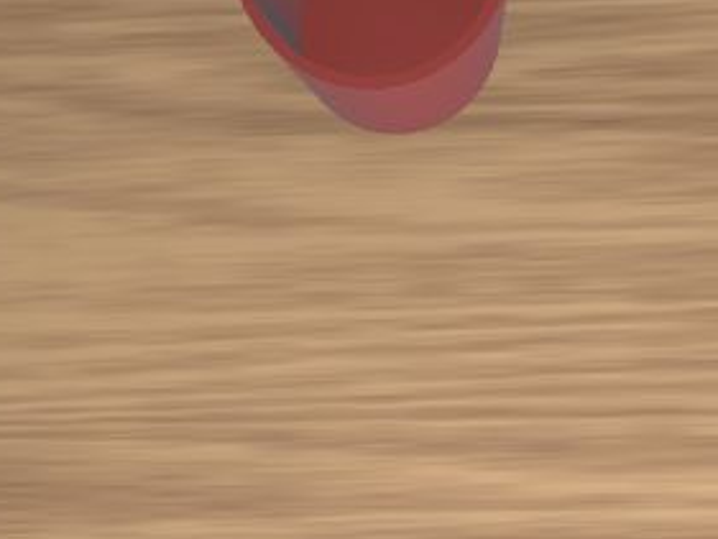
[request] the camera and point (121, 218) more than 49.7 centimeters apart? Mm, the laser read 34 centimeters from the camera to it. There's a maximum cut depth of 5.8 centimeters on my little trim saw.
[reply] no
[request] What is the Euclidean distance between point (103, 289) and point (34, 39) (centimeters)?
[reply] 8.3
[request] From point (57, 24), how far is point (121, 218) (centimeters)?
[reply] 6.5
